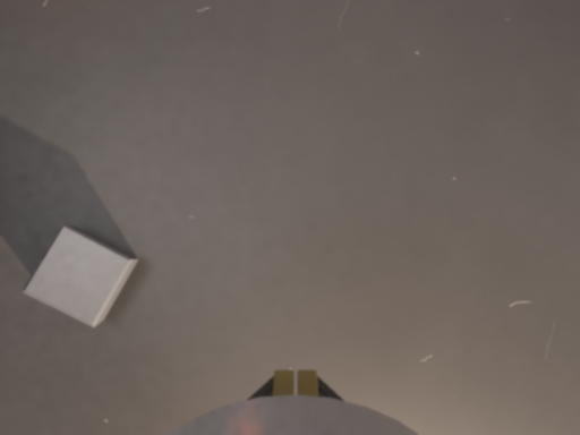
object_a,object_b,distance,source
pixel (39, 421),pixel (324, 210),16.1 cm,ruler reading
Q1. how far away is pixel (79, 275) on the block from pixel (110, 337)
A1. 4.3 cm

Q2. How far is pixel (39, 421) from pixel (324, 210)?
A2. 16.1 cm

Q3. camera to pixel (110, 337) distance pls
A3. 23.6 cm

